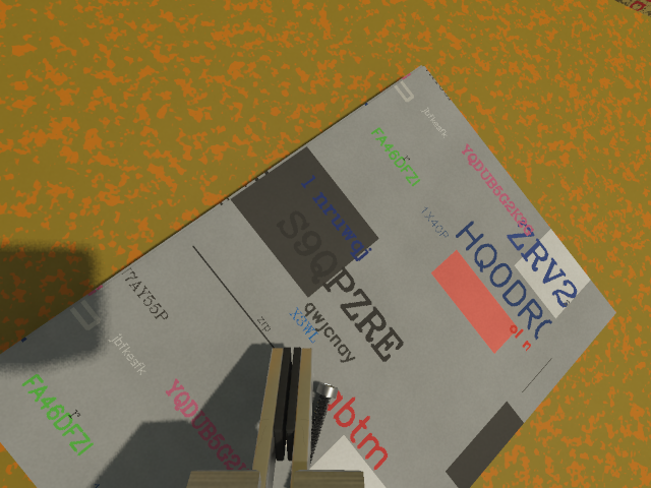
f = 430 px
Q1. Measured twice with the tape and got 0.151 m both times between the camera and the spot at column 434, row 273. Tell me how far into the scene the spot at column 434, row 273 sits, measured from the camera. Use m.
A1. 0.151

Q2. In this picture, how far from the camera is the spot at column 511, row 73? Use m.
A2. 0.191

